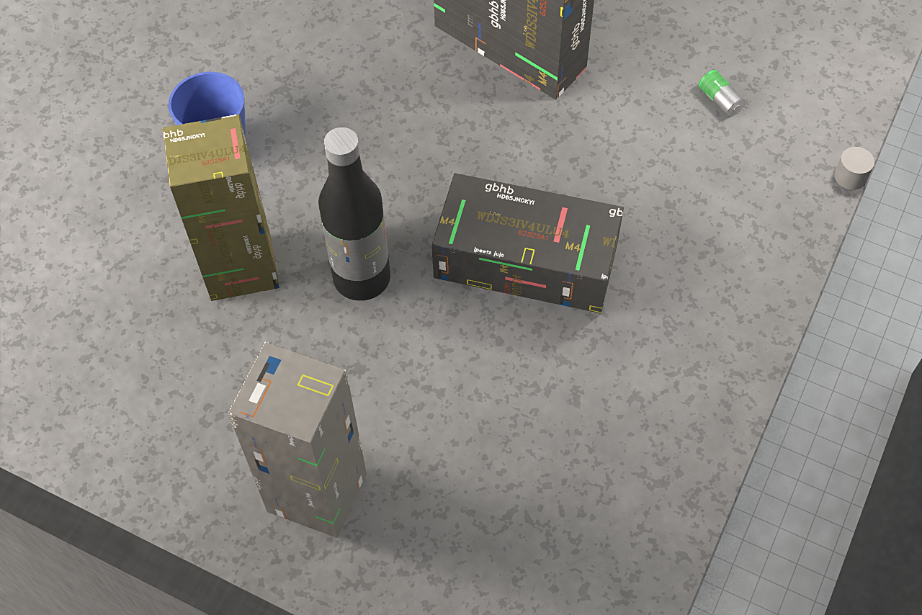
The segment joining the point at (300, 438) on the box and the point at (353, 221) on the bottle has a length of 26.6 cm.
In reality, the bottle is 5.8 cm wide.
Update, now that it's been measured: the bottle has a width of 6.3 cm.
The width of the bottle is 6.3 cm.
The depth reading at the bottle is 131.2 cm.
